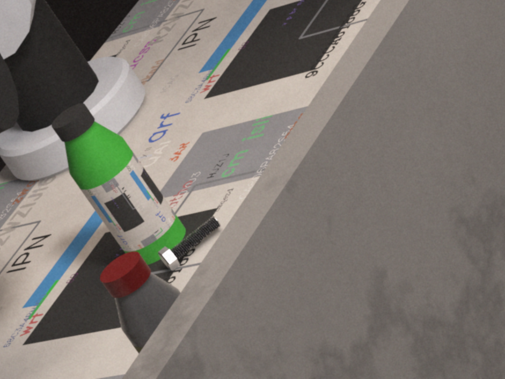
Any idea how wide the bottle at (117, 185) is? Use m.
0.05
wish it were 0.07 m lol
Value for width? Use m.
0.05
